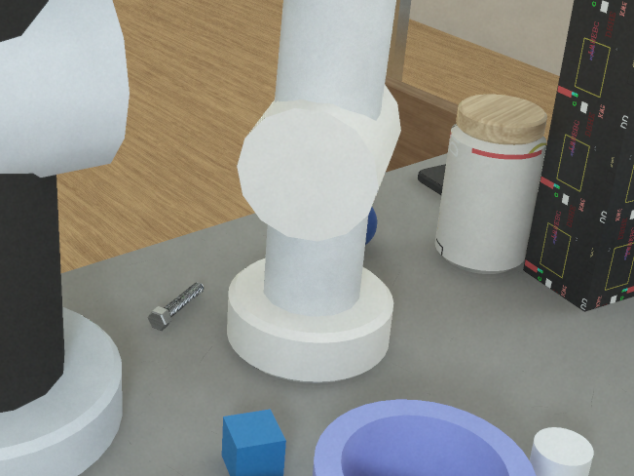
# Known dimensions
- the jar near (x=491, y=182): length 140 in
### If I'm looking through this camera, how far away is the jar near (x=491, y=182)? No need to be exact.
27 in.

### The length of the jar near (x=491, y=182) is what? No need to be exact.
It looks closer to 5 in, so I'd double-check that 140 in.

